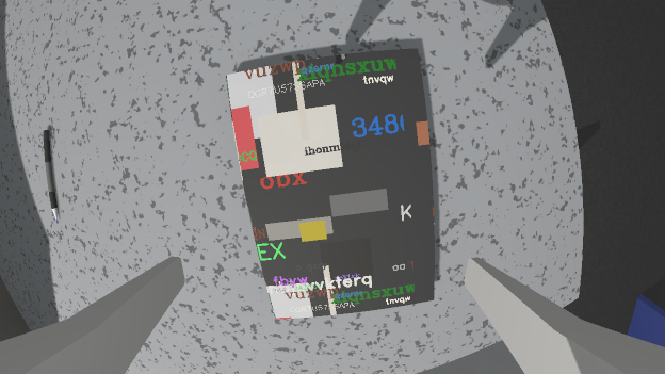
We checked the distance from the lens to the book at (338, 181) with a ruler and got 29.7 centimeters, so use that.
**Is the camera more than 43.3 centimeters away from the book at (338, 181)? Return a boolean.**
false

